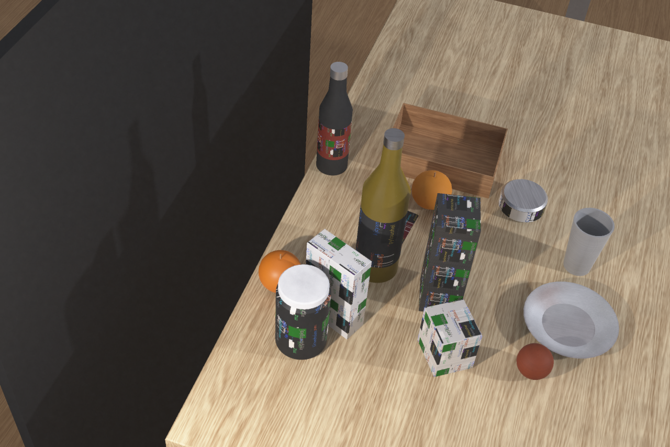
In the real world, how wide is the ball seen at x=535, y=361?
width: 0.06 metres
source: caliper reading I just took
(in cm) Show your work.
Actual size ≈ 6.0 cm (as stated)
Answer: 6.0 cm
